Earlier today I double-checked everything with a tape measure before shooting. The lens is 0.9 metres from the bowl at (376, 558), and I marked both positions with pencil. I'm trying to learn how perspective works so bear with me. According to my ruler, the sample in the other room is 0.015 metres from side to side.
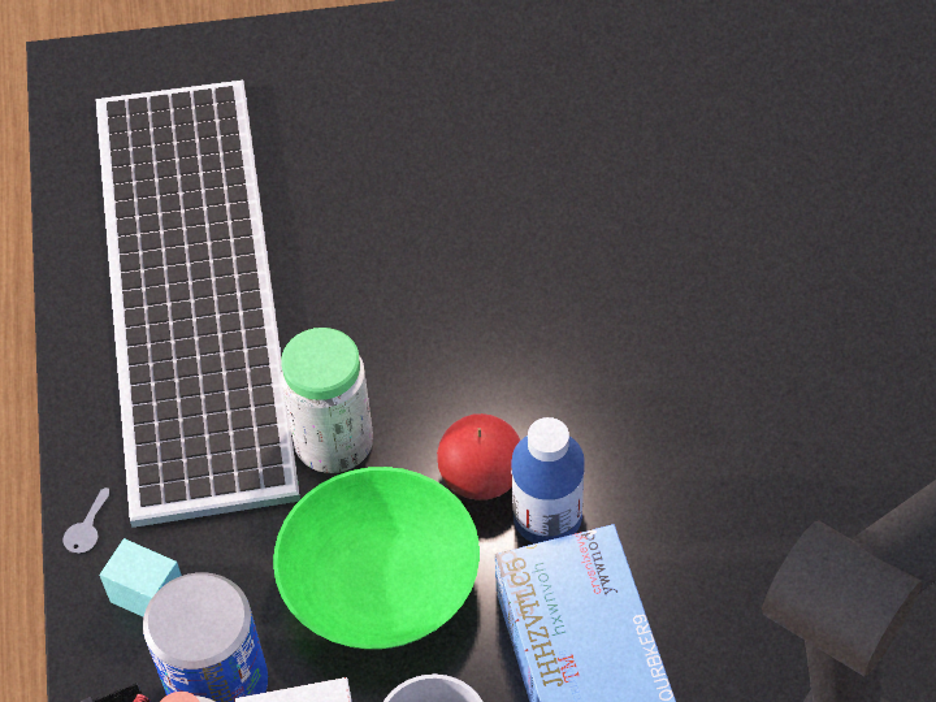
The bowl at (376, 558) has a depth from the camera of 0.9 metres.
